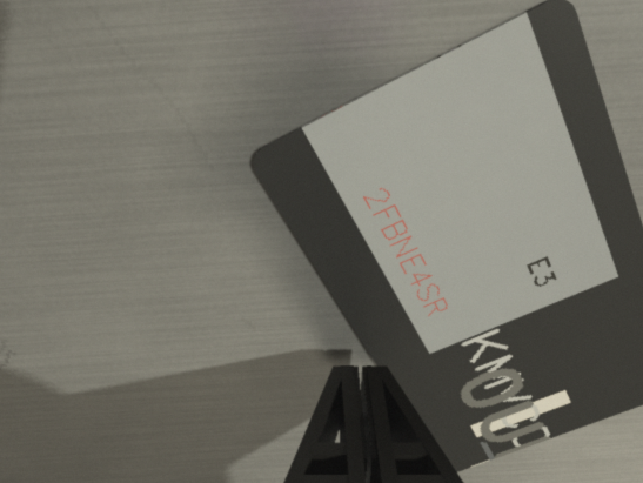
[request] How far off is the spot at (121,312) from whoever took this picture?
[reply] Depth: 118 mm.
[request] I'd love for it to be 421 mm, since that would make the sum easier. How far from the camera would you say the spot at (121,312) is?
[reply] I'd estimate 118 mm.
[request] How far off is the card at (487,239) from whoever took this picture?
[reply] Roughly 112 mm.
